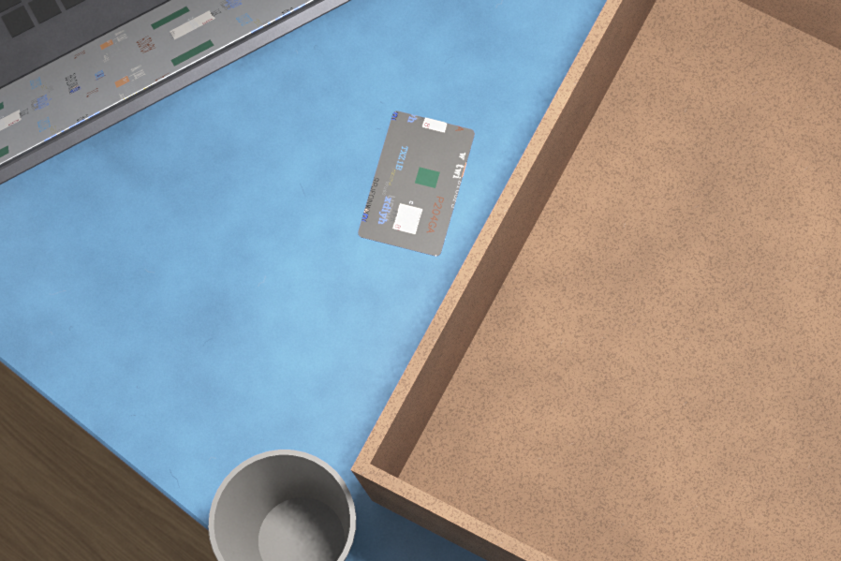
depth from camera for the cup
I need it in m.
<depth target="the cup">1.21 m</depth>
1.21 m
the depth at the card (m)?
1.26 m
